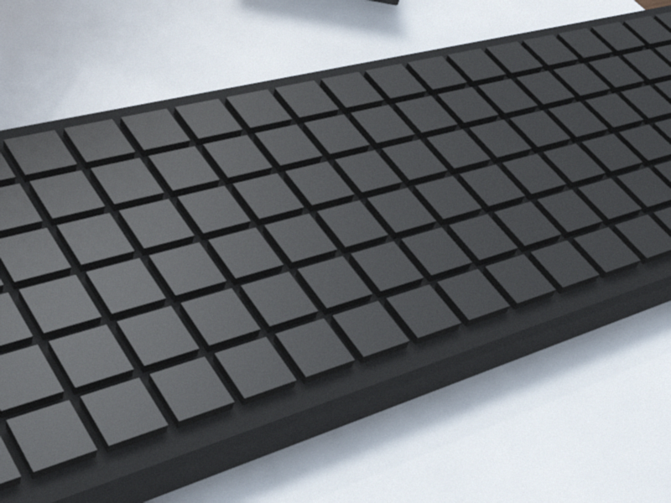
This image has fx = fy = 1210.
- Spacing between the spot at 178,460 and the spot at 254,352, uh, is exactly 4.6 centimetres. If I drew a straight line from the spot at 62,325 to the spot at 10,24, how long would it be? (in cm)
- It comes to 18.3 centimetres.
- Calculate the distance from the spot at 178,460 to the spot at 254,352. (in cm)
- I get 4.6 centimetres.
